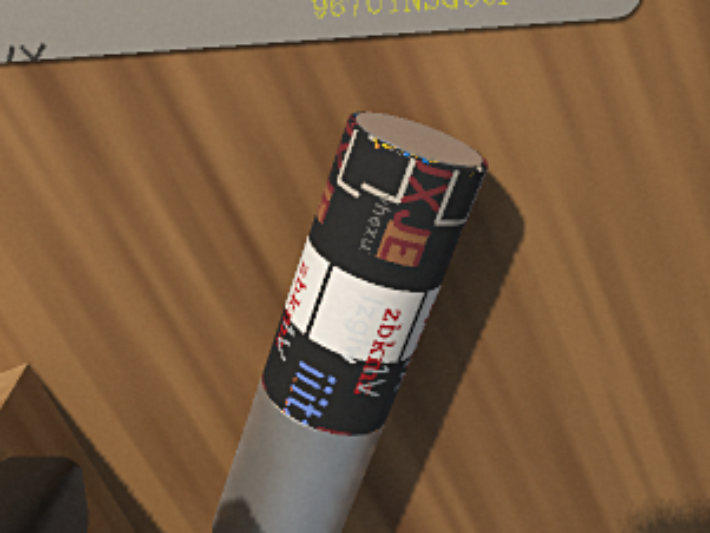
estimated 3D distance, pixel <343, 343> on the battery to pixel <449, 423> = 1.4 in
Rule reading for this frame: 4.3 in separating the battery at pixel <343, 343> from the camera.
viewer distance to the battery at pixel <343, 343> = 4.3 in
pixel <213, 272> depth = 4.9 in
